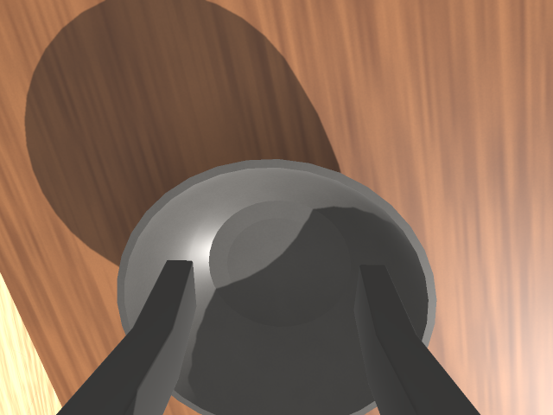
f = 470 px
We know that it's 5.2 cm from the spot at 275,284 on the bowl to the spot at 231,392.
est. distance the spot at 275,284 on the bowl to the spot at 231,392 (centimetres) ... 5.2
